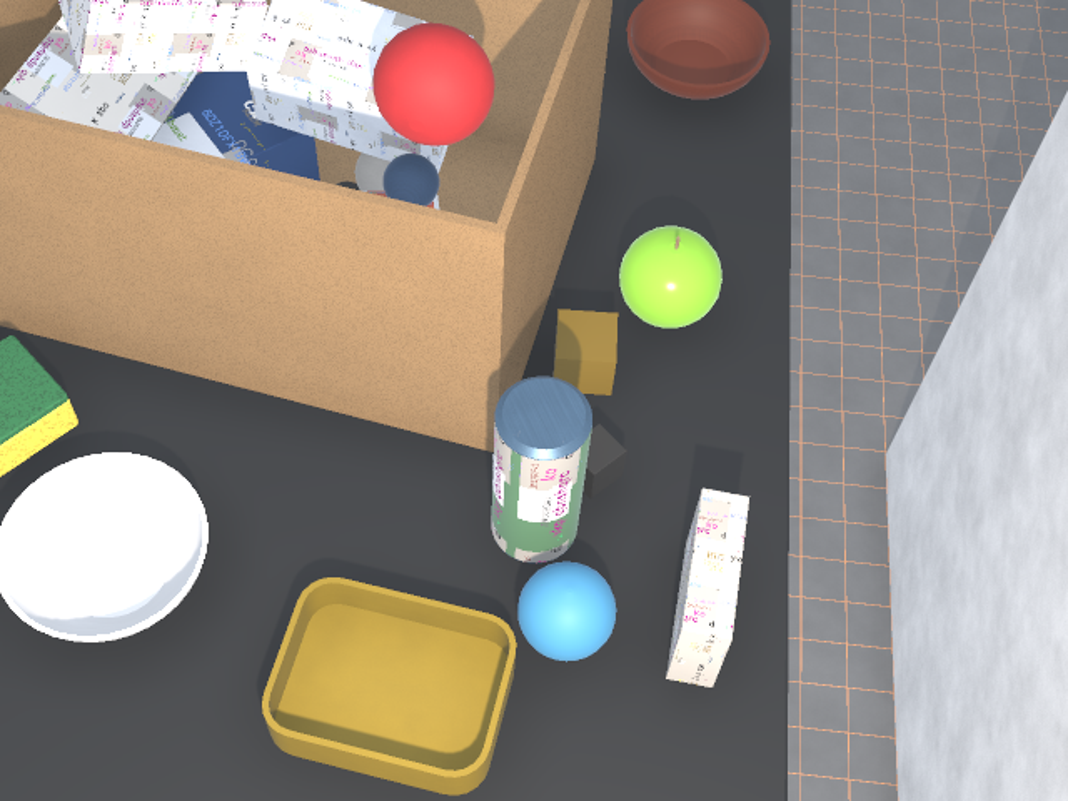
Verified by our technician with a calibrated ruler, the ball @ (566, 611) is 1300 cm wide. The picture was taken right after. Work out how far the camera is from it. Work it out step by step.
1300 cm can't be right, so I'll go by the picture.
Real size ~ 5.5 cm
Edges: (518, 611), (614, 611)
Apparent size = 614 - 518 = 96 px
Focal length ~ 1410 px
Distance from the camera = focal length * real size / apparent size = 1410 * 5.5 / 96 = 80.8 cm
